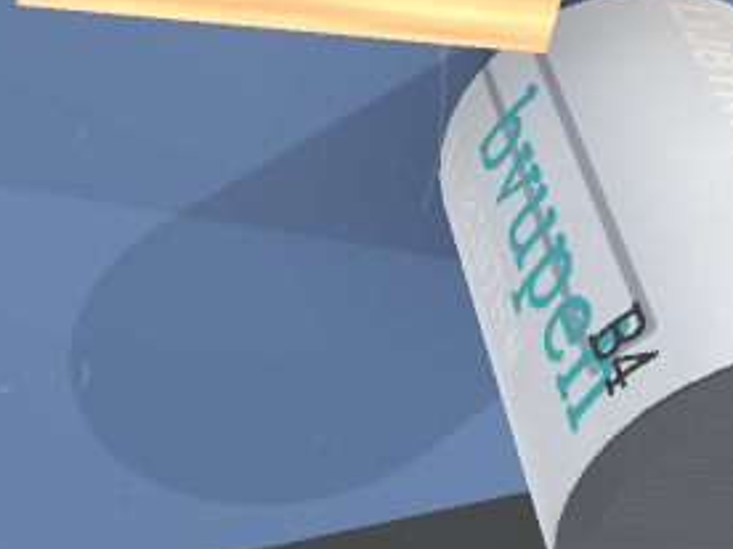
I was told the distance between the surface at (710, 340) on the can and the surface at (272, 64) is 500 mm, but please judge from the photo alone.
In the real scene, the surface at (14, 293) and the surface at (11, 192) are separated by 25 mm, point to point.
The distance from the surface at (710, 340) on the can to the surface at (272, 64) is 114 mm.
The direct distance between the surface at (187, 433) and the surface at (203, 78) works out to 93 mm.
